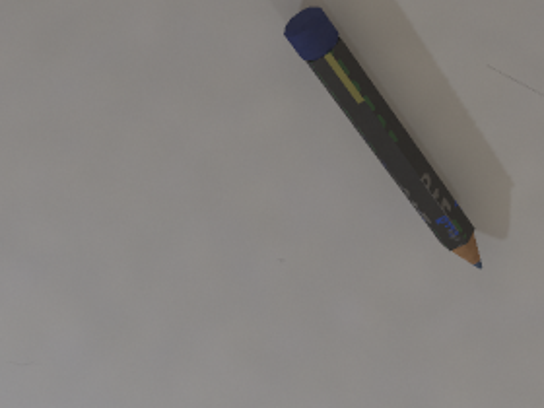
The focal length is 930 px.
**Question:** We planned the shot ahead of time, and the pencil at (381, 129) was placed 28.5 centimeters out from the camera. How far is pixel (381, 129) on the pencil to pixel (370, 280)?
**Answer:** about 7.7 centimeters

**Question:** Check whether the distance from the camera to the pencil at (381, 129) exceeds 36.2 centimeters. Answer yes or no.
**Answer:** no

